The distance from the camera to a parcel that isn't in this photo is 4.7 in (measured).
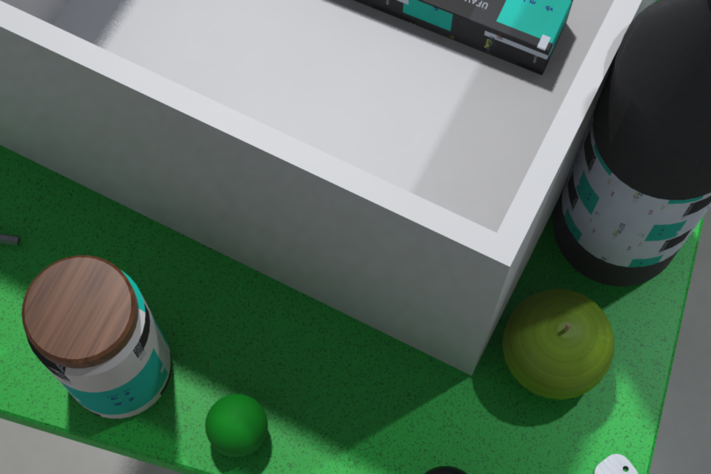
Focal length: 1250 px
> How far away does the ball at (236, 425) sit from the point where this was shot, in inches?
Roughly 30.6 in
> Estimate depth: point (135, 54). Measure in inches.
Roughly 35.8 in
